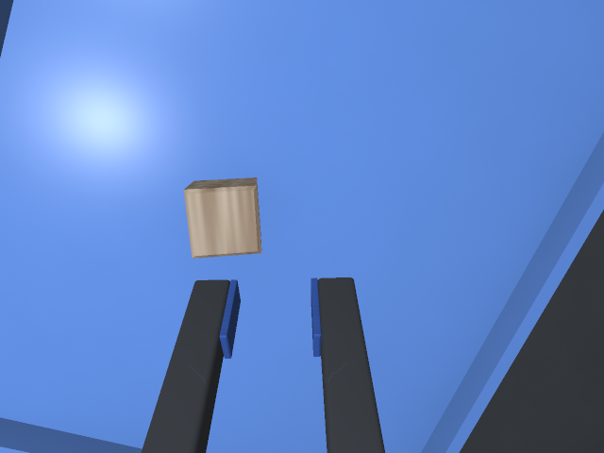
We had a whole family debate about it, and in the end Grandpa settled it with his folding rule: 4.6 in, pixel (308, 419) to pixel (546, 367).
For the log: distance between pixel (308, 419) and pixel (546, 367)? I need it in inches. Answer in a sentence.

The stated value is 4.6 in.

